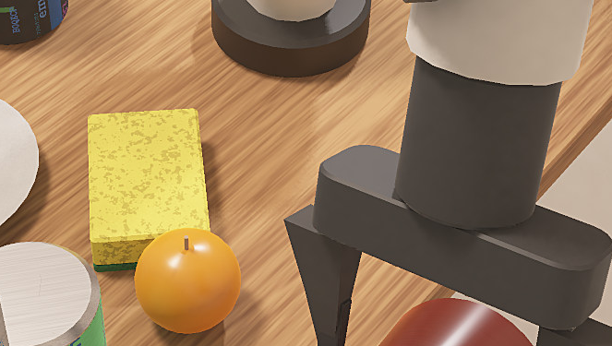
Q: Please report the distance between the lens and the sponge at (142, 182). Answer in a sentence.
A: In camera coordinates, the sponge at (142, 182) has a depth of 81.7 centimeters.
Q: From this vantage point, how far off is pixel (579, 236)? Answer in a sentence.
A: In camera coordinates, pixel (579, 236) has a depth of 52.3 centimeters.
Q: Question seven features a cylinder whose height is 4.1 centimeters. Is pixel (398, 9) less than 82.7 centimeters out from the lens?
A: No
